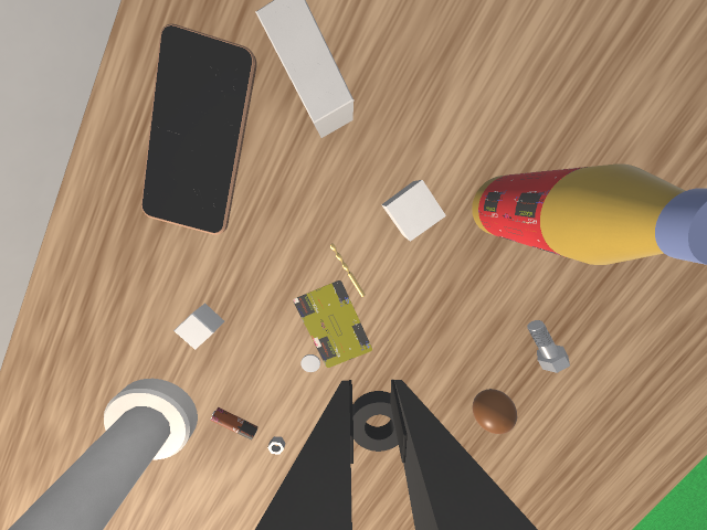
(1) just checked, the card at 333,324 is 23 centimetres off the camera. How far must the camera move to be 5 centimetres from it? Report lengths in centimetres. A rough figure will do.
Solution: 18 centimetres.
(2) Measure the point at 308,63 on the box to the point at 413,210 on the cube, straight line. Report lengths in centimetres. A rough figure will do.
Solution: About 10 centimetres.
